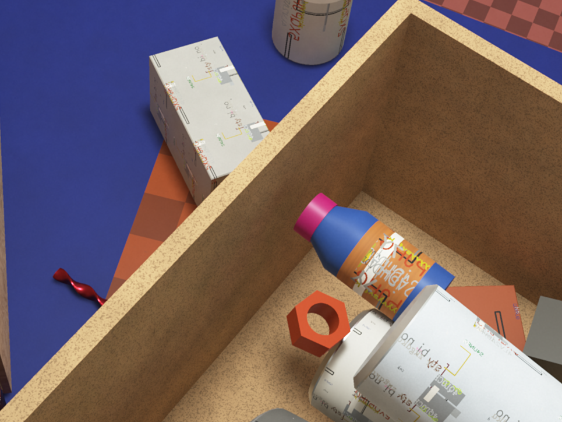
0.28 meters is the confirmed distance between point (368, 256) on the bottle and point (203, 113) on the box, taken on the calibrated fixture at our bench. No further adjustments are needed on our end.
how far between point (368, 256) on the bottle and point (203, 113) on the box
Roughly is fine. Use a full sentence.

From point (368, 256) on the bottle to point (203, 113) on the box it is 0.28 meters.

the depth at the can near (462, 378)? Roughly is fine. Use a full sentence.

Relative to the camera, the can near (462, 378) sits at a depth of 0.67 meters.

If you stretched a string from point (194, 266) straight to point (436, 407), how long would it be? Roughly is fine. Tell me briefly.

Straight-line distance, point (194, 266) to point (436, 407): 0.2 meters.

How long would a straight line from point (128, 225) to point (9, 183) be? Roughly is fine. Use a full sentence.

Taking depth into account, point (128, 225) and point (9, 183) are 0.12 meters apart.

